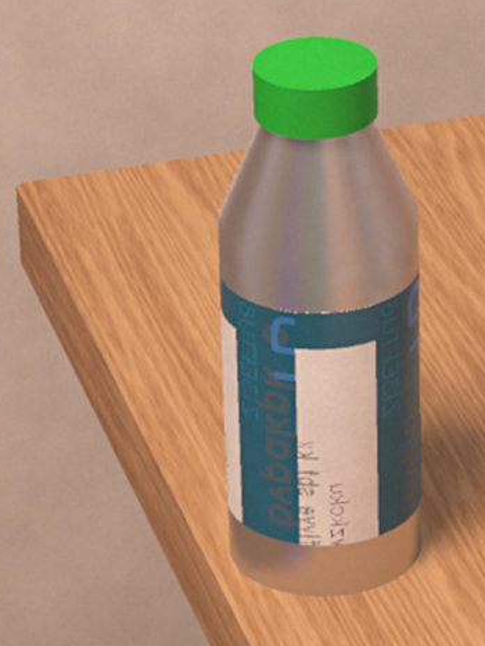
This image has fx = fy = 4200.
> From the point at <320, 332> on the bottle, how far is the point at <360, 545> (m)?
0.062 meters
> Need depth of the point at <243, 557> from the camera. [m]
1.053 meters
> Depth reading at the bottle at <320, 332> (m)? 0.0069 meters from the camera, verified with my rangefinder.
About 1.009 meters, going by the photo. Is 0.0069 meters a typo?
